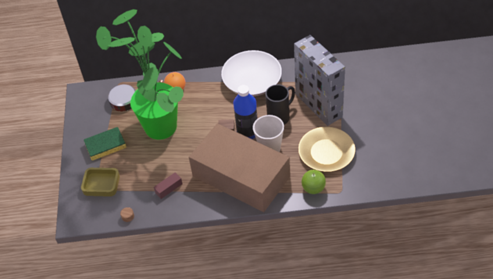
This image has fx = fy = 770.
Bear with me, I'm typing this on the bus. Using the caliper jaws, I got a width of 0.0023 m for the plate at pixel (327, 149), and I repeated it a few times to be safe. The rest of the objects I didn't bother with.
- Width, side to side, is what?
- 0.0023 m can't be right. It looks like about 0.15 m.
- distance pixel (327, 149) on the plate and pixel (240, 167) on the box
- approx. 0.28 m
